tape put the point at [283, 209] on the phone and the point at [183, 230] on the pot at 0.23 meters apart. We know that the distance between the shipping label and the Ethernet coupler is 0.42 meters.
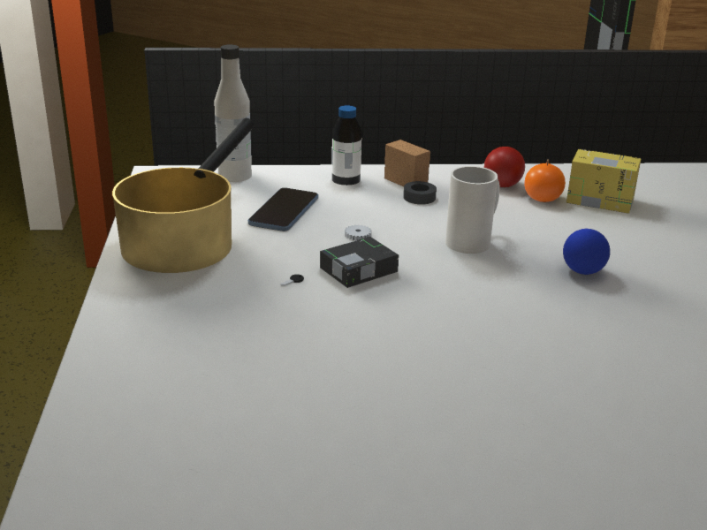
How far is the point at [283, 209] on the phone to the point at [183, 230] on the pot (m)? 0.23 meters
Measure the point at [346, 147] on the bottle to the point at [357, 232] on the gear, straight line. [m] 0.2 meters
